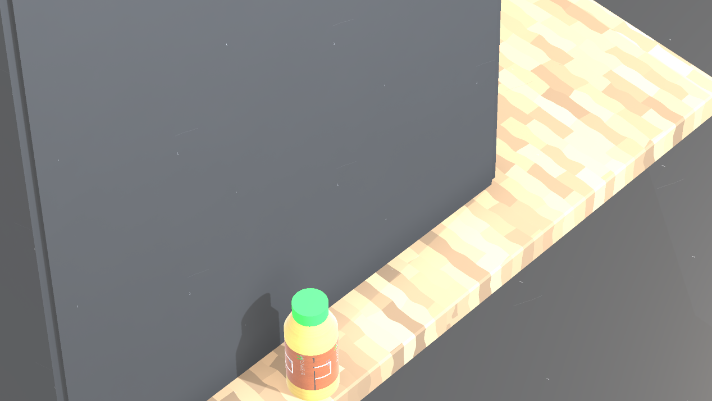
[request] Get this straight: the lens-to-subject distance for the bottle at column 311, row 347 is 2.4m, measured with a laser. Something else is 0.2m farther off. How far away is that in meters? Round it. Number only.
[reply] 2.6
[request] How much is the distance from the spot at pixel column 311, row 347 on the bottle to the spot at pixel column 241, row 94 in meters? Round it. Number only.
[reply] 0.3
